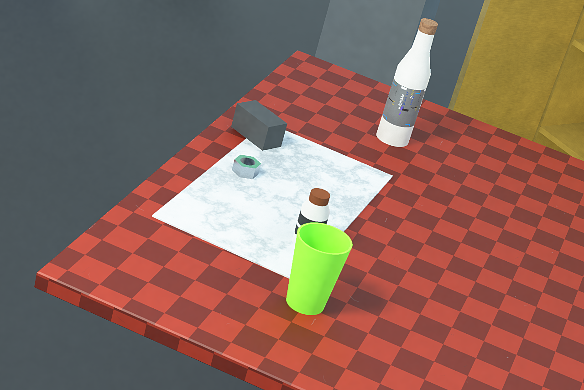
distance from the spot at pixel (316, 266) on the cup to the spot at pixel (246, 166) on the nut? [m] 0.37 m
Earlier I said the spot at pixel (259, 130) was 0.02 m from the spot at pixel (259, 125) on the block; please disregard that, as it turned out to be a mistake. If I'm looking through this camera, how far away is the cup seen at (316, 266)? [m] 1.79 m
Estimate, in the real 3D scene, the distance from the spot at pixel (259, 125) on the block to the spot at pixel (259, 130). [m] 0.01 m
